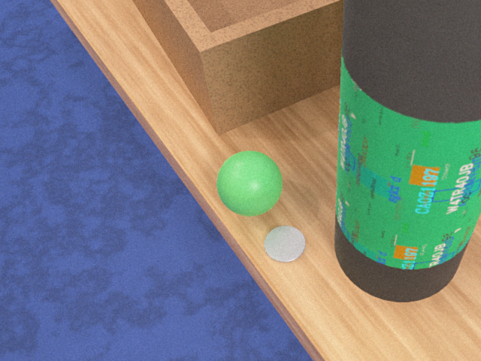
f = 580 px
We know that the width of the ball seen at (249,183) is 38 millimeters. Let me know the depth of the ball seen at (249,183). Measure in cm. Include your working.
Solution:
True span ≈ 3.8 cm (given)
Edges: (216, 183), (282, 183)
Span in pixels = 282 - 216 = 66 px
Depth = focal length × true span / span in pixels = 580 × 3.8 / 66 = 33.4 cm
